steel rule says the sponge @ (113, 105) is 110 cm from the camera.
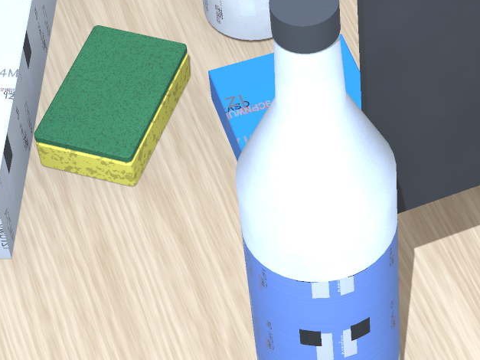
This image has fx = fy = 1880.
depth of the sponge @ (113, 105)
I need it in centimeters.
That's 110 centimeters.

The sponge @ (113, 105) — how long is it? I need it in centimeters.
9.7 centimeters end to end.

